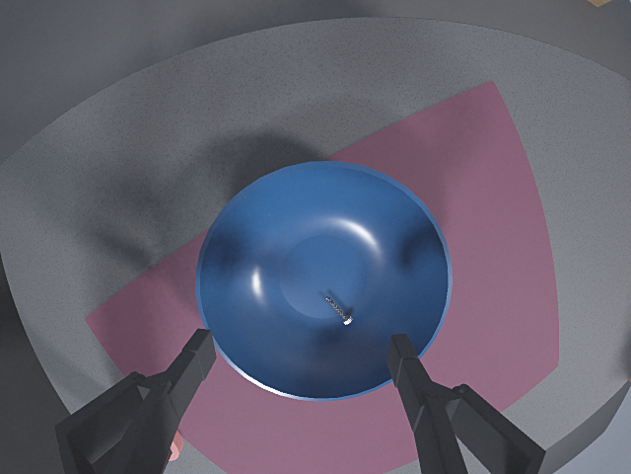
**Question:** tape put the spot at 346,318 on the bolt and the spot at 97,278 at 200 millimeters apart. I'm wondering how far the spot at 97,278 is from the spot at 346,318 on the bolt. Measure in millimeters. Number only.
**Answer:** 200

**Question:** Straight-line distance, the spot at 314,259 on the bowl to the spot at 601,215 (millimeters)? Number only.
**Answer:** 306

